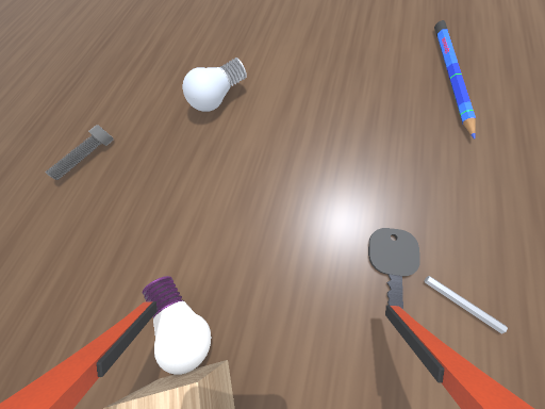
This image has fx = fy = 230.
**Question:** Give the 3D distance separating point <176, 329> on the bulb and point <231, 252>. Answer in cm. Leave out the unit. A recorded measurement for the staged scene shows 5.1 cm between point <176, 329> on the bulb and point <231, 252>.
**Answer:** 5.1

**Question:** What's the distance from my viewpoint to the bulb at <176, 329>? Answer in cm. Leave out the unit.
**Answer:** 11.1

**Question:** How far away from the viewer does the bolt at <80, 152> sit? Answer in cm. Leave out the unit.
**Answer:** 18.5

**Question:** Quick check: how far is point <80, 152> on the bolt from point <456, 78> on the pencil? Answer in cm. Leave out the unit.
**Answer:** 29.3

